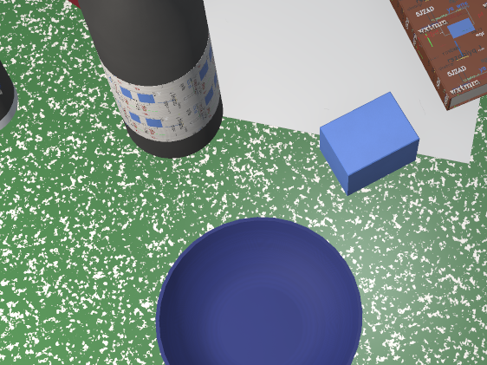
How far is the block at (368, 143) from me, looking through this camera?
about 104cm
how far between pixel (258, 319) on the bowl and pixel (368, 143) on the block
about 17.1cm
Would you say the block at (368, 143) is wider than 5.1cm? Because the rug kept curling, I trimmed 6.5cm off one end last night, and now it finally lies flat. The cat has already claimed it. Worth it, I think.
yep
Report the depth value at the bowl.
about 102.6cm
